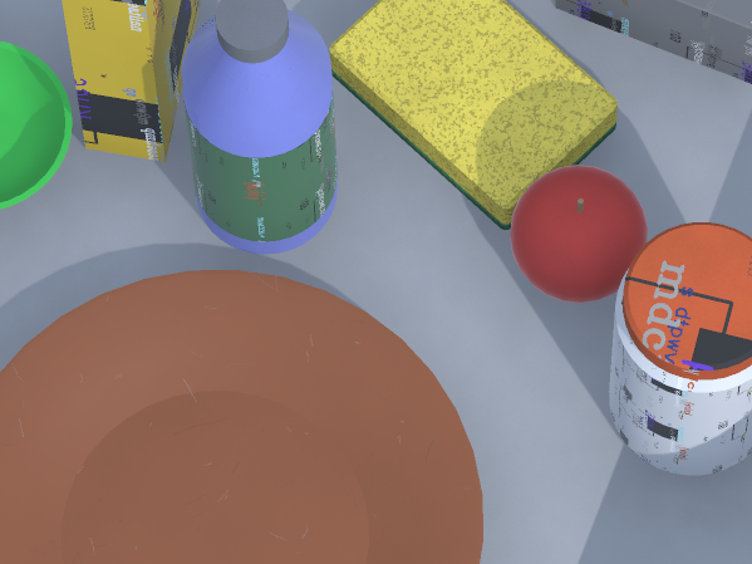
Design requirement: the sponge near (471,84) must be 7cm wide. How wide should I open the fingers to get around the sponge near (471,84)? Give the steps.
Distance from the camera ≈ 239.2 cm
Edges: (416, 150), (530, 23)
Size in pixels = sqrt((530 - 416)^2 + (150 - 23)^2) = 171 px
Focal length ≈ 5420 px
Actual size = distance from the camera * size in pixels / focal length = 239.2 * 171 / 5420 = 7.5 cm
